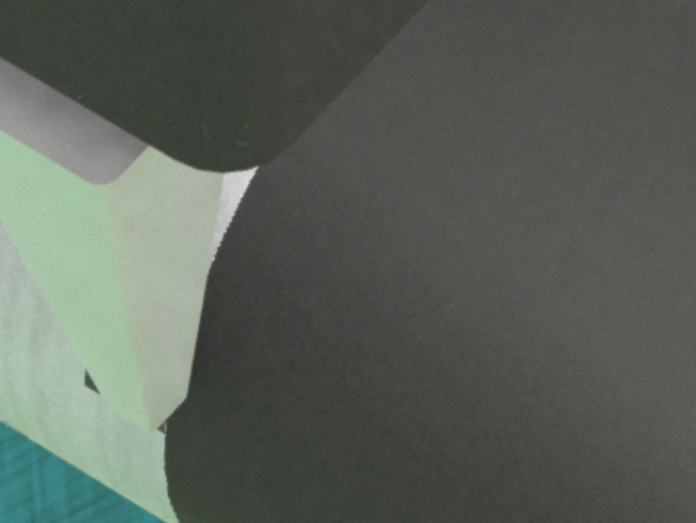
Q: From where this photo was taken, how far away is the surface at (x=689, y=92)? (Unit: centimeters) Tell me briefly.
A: The depth is 73.6 cm.
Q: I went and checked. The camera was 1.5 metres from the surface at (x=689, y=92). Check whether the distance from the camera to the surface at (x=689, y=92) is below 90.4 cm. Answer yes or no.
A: no
